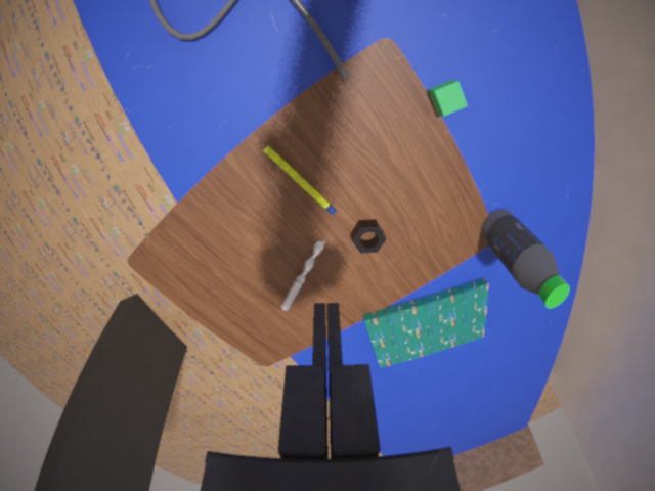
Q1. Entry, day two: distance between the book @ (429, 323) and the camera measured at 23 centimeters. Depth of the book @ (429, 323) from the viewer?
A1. 23 centimeters.

